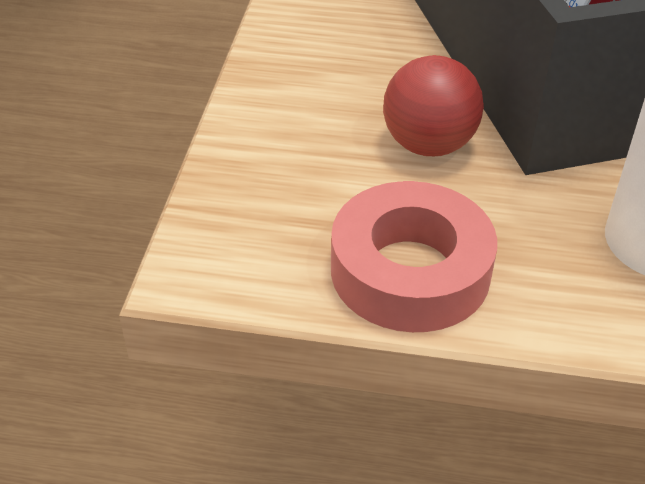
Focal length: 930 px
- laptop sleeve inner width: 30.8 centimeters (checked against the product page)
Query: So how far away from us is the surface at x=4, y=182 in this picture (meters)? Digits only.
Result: 1.36
